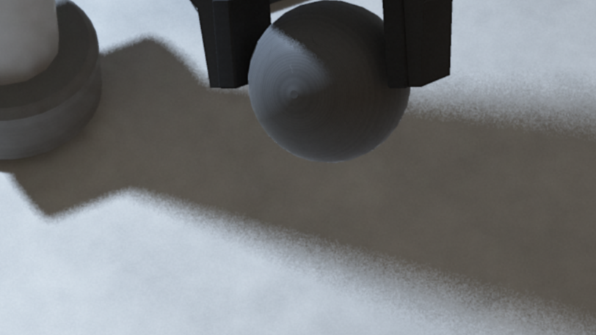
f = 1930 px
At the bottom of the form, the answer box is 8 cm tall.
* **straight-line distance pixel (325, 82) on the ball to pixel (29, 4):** 37 cm
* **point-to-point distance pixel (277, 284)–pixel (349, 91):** 37 cm
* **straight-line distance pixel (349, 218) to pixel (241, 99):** 9 cm
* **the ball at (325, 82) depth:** 49 cm
